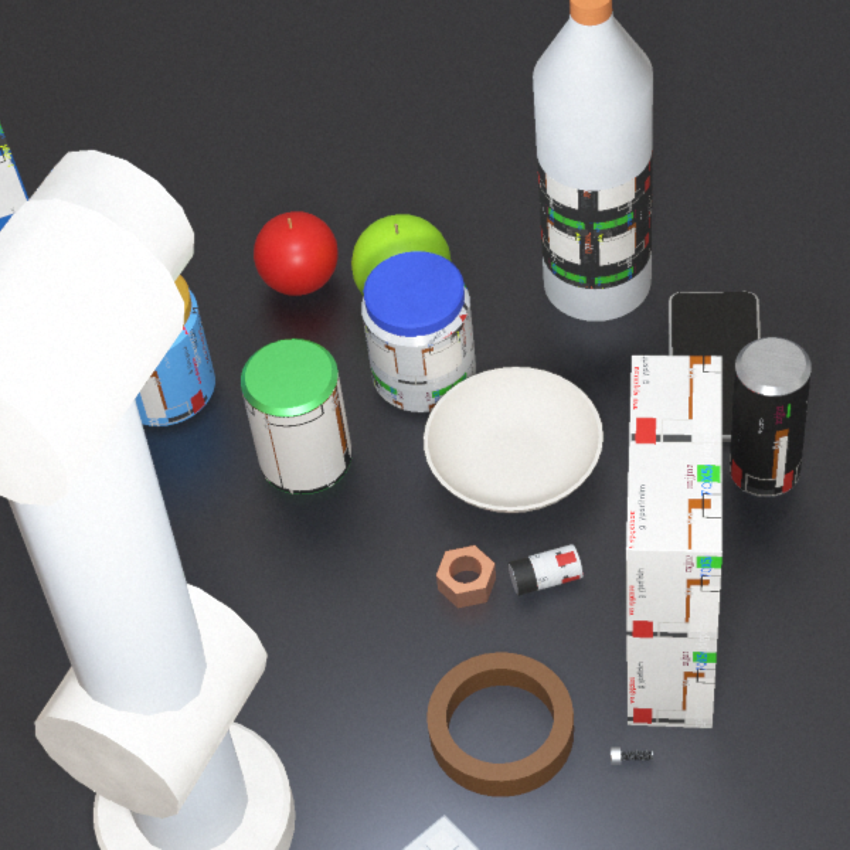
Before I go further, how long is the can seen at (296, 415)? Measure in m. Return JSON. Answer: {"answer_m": 0.12}
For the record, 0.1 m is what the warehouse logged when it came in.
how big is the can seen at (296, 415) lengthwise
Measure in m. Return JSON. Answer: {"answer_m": 0.1}
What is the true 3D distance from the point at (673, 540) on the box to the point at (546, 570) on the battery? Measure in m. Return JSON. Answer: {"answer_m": 0.2}
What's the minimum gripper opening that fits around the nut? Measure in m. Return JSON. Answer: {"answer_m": 0.03}
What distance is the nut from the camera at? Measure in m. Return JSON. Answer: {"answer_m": 1.29}
